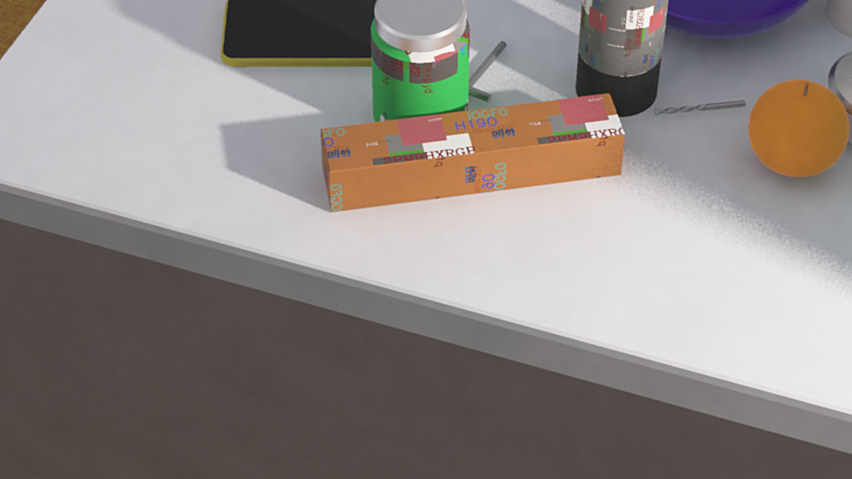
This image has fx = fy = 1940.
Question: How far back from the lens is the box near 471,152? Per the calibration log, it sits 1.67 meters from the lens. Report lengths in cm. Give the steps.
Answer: Depth: about 167.0 cm, as given
So the depth is 167.0 cm.
